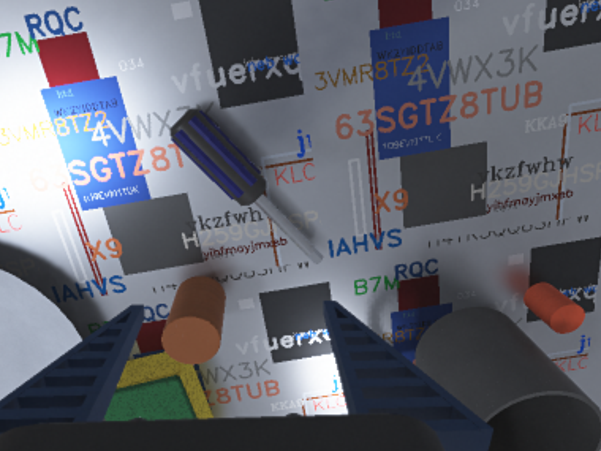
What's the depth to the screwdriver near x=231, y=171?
The depth is 242 mm.
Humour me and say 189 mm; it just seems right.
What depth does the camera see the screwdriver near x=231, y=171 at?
The screwdriver near x=231, y=171 sits about 242 mm away.
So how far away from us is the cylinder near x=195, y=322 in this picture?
Somewhere near 254 mm.
